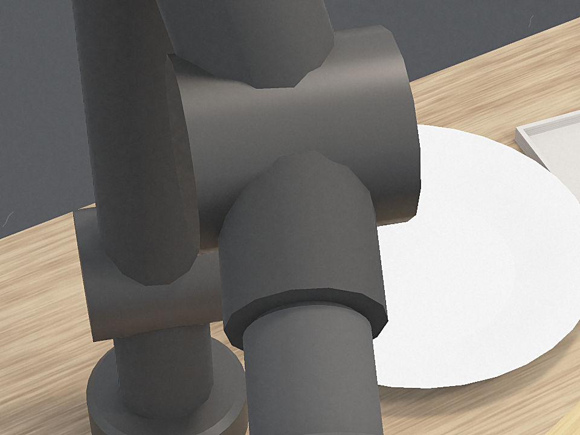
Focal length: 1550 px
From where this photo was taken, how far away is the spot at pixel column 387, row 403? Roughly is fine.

89cm

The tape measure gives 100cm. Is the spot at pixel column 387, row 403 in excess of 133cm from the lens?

no

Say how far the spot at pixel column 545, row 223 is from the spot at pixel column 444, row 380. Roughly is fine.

17cm

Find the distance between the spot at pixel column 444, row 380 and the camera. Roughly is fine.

98cm

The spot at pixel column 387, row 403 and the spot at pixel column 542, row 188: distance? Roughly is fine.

22cm

